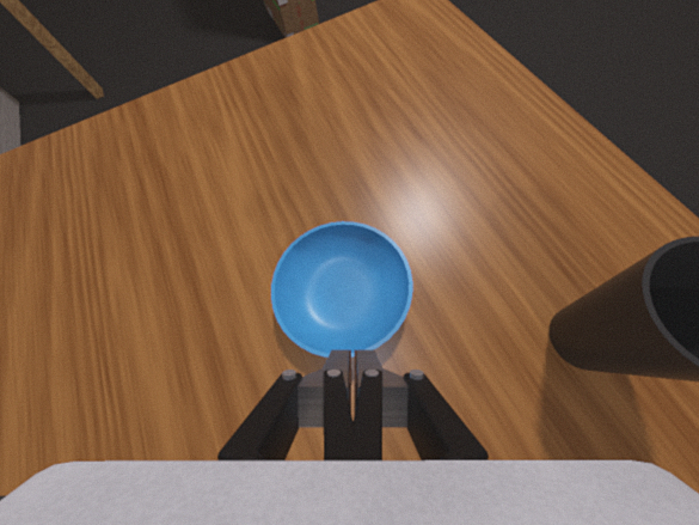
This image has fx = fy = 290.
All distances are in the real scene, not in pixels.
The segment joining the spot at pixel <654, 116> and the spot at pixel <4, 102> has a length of 298 centimeters.
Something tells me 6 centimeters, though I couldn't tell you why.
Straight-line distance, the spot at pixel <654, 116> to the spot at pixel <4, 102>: 298 centimeters.
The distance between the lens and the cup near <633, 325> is 15 centimeters.
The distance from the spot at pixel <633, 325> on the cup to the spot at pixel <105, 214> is 46 centimeters.
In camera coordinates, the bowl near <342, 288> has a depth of 26 centimeters.
